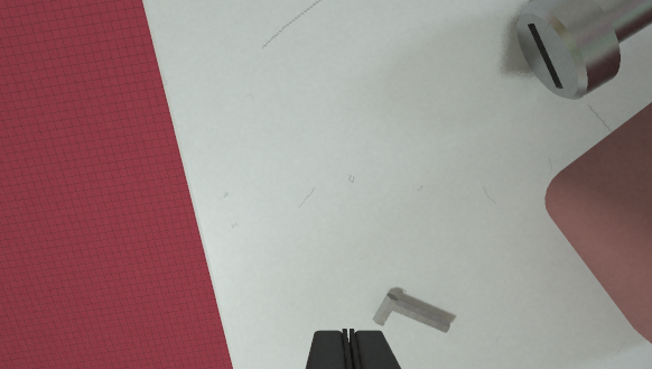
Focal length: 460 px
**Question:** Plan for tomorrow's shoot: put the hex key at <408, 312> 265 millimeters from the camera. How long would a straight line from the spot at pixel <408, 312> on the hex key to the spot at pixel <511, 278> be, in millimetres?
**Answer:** 51 mm

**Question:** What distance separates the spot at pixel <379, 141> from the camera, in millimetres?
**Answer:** 192 mm

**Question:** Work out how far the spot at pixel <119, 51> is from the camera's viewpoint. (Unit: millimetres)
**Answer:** 766 mm

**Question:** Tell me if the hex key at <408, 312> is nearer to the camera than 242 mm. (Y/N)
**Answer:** Y

